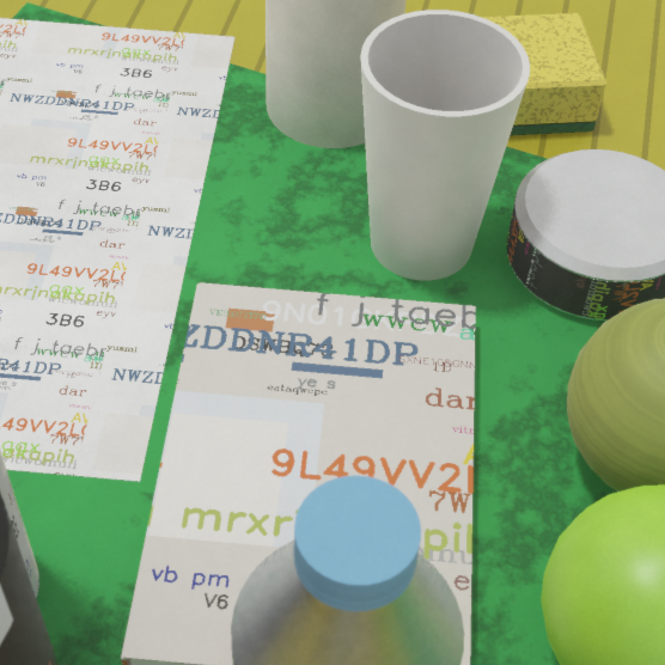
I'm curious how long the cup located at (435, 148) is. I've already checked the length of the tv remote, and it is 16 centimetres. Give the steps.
Depth ≈ 54.5 cm
Edge pixels: (445, 10), (445, 276)
Size in the image = 276 − 10 = 266 px
Focal length ≈ 1220 px
Physical size = depth × size in the image / focal length = 54.5 × 266 / 1220 = 11.9 cm
